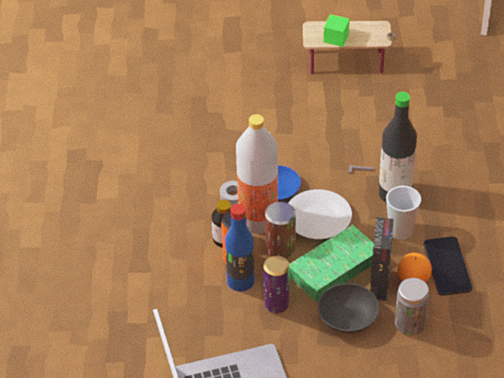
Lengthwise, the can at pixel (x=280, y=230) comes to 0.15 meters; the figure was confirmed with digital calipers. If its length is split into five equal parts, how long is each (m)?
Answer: 0.03 meters
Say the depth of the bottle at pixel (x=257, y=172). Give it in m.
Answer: 4.01 meters
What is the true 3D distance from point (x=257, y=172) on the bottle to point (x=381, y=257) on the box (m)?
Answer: 0.4 meters
